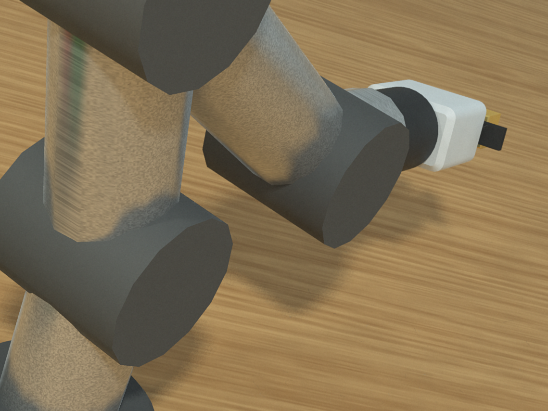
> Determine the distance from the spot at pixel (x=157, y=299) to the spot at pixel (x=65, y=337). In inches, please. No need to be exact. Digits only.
2
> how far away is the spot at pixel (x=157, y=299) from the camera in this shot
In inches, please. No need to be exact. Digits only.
20
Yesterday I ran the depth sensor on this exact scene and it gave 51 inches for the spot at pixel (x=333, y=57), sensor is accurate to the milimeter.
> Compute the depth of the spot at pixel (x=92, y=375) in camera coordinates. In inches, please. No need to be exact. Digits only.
21
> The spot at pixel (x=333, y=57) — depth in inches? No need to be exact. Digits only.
51
